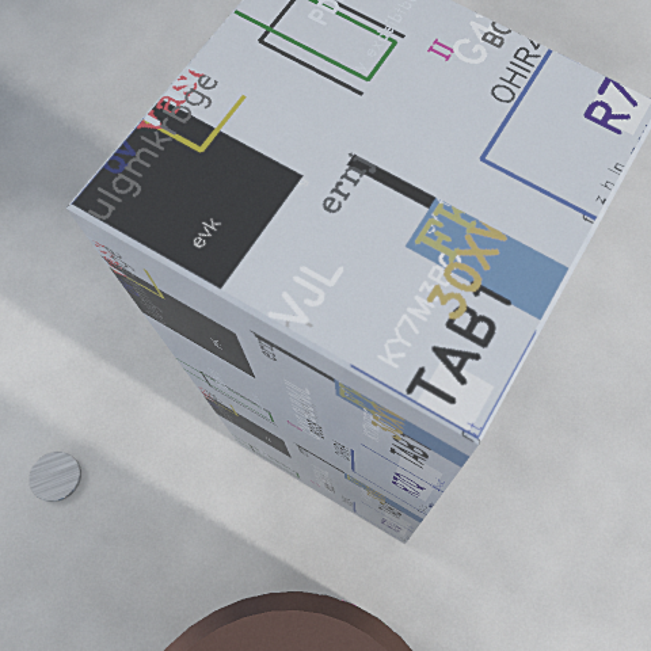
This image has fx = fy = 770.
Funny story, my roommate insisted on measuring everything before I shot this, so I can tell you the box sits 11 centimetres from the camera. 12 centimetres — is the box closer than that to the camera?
yep

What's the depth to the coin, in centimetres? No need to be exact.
26 centimetres

